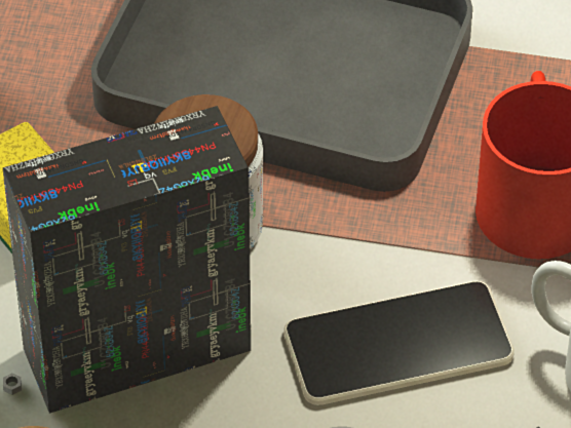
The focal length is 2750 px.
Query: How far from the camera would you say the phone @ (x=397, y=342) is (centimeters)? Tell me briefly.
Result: Around 199 cm.
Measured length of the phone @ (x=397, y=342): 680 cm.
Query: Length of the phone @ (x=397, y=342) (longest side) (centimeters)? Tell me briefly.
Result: That 680 cm doesn't fit this picture. I'd estimate 16 cm.
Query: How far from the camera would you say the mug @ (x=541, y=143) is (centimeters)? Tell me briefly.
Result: The mug @ (x=541, y=143) sits about 208 cm away.
